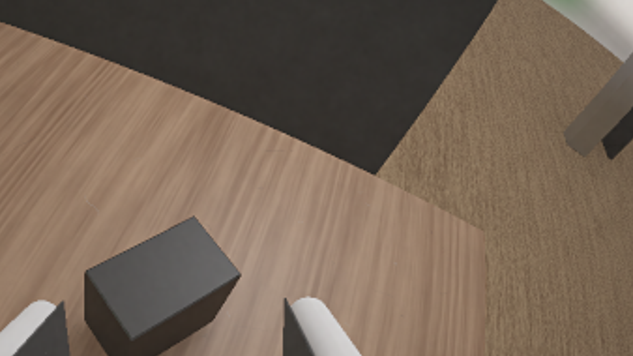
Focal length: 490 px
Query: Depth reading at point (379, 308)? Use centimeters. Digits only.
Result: 29.1
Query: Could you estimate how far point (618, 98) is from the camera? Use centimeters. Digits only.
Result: 203.2
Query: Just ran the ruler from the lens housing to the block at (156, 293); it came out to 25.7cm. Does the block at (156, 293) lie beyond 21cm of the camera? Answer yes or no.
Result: yes
